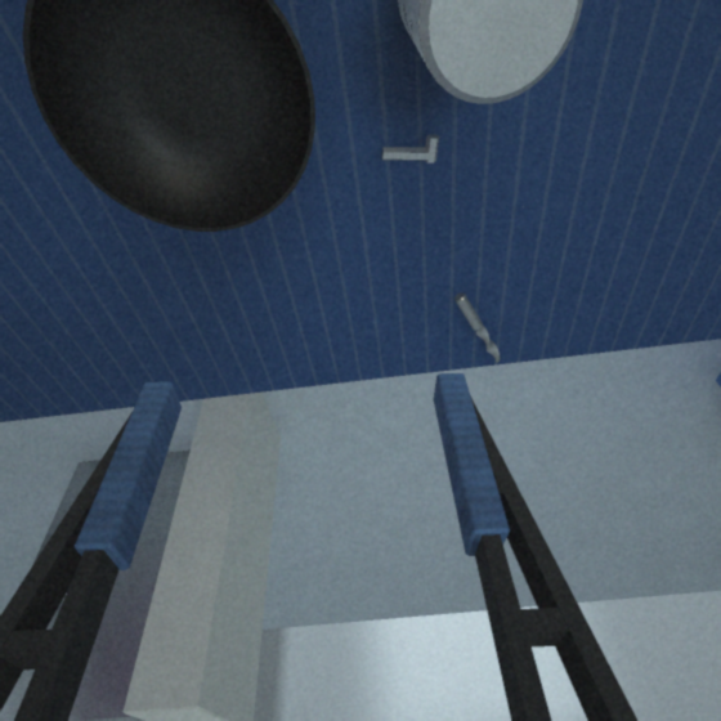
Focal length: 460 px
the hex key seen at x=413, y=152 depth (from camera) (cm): 34.9
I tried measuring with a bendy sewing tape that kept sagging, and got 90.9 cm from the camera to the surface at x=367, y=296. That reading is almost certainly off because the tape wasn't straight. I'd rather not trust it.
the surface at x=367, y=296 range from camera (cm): 45.3
